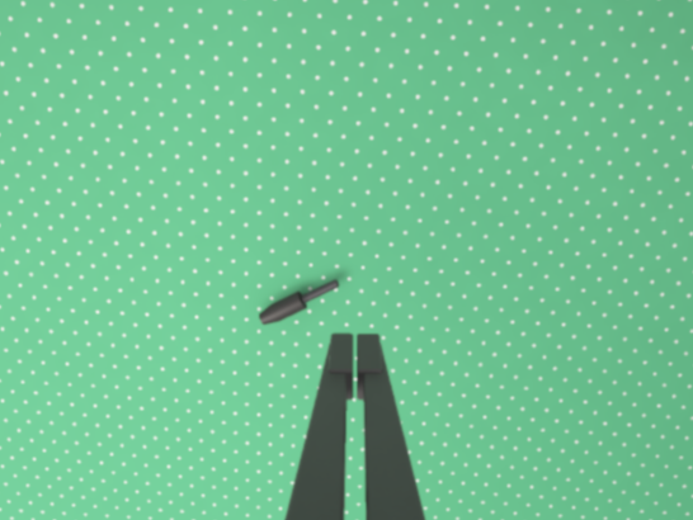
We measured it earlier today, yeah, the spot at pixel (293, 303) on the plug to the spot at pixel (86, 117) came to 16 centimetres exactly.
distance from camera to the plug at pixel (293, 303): 38.3 centimetres
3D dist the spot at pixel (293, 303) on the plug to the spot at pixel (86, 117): 16 centimetres
